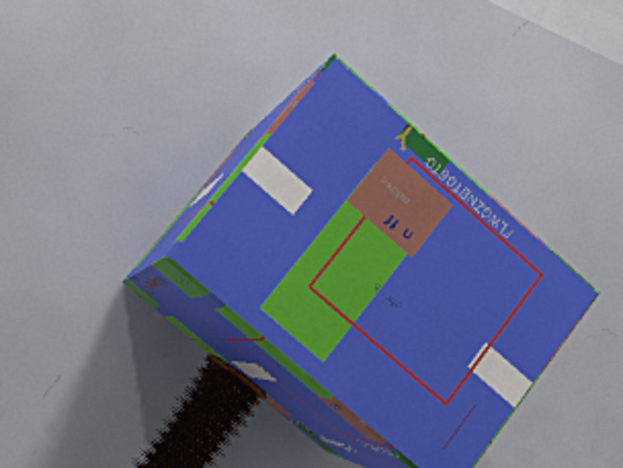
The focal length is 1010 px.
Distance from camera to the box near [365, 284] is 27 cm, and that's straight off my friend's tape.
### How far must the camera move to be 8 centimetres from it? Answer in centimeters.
19

